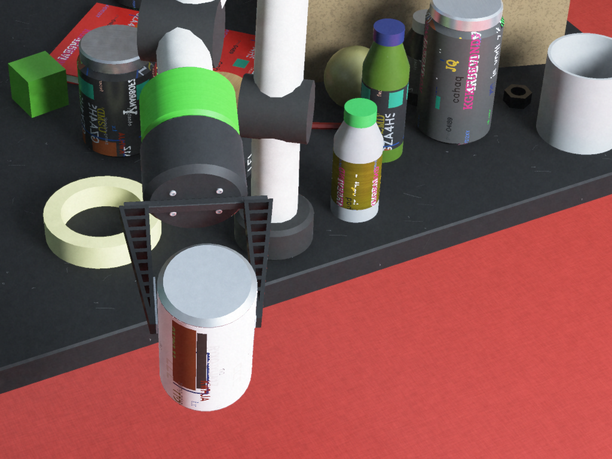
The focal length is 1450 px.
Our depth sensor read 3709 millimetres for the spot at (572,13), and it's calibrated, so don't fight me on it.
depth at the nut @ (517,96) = 1829 millimetres
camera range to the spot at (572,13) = 3709 millimetres
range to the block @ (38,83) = 1767 millimetres
